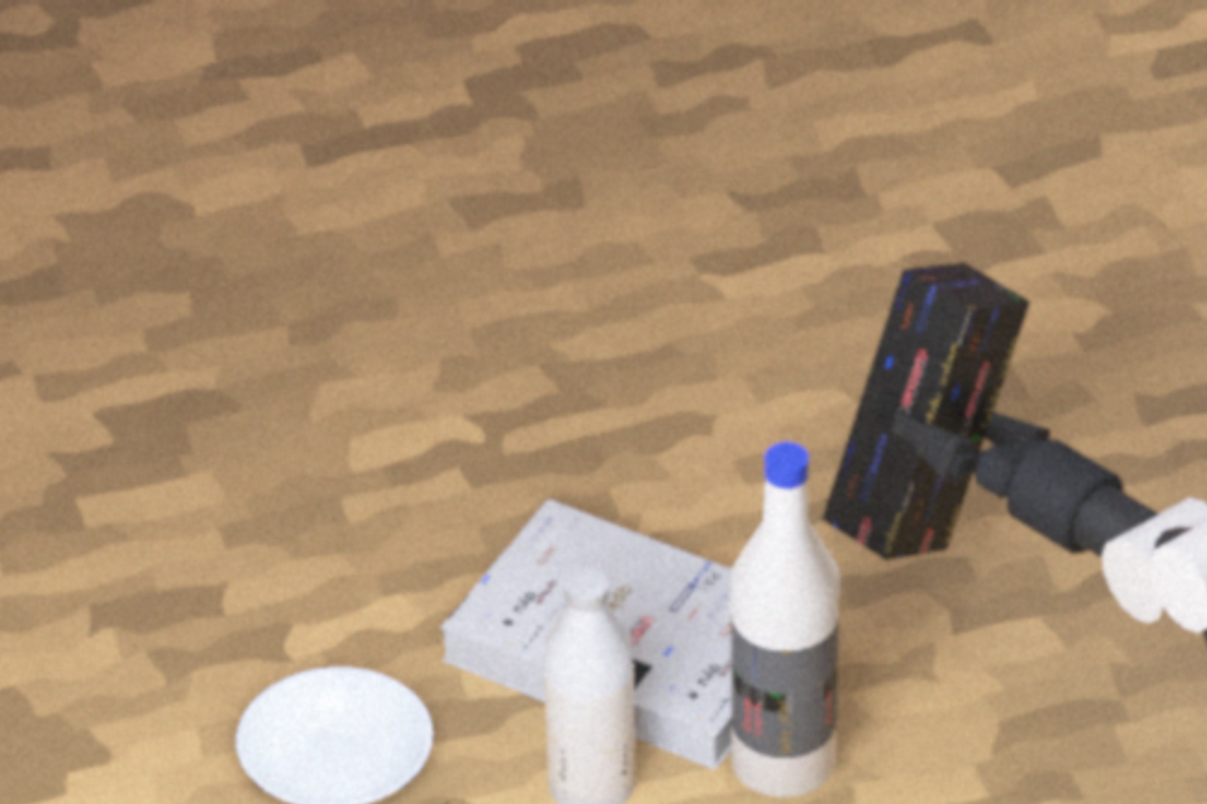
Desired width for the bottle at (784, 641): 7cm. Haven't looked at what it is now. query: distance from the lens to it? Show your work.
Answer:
Actual size ≈ 7.3 cm
Edge pixels: (733, 619), (837, 619)
Size in pixels = 837 − 733 = 104 px
Focal length ≈ 5400 px
Depth = focal length × actual size / size in pixels = 5400 × 7.3 / 104 = 379.0 cm
